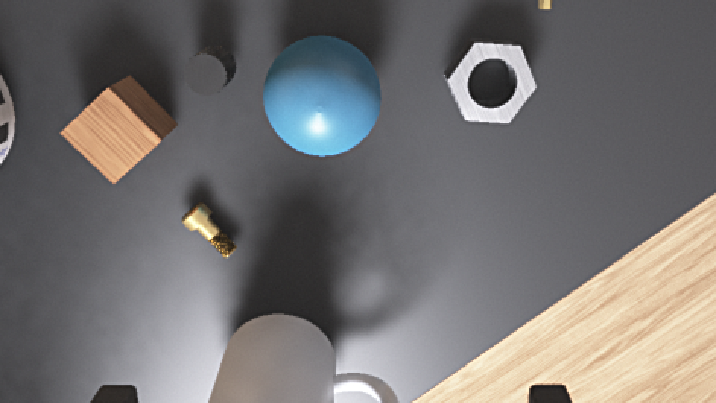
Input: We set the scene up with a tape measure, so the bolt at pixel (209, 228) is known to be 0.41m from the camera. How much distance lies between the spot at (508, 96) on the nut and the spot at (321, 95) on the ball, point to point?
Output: The segment joining the spot at (508, 96) on the nut and the spot at (321, 95) on the ball has a length of 0.11m.
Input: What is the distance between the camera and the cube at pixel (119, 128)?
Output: In camera coordinates, the cube at pixel (119, 128) has a depth of 0.366m.
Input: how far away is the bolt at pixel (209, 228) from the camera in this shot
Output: The camera depth at the bolt at pixel (209, 228) is 0.41m.
